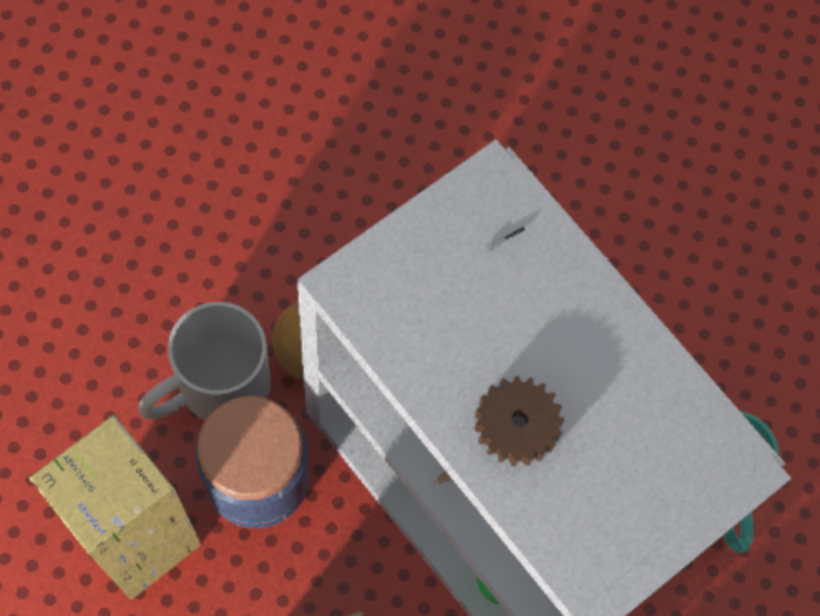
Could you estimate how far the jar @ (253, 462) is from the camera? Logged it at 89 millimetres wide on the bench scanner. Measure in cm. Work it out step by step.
Actual size ≈ 8.9 cm (given)
Edges: (196, 462), (307, 462)
Apparent size = 307 - 196 = 111 px
Focal length ≈ 1410 px
Depth = focal length × actual size / apparent size = 1410 × 8.9 / 111 = 113.1 cm
